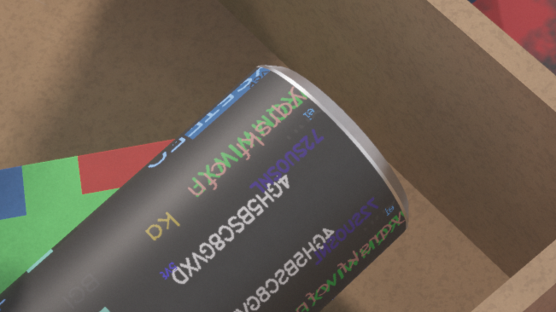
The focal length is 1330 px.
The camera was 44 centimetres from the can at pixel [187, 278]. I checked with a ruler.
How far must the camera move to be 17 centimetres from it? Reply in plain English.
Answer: It works out to 27 centimetres.
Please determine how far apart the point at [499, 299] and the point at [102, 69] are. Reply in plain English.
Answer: I get 29.8 centimetres.
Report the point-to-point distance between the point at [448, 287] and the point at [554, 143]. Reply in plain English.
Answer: I get 13 centimetres.
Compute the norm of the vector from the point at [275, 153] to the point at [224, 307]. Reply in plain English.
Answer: It comes to 5.5 centimetres.
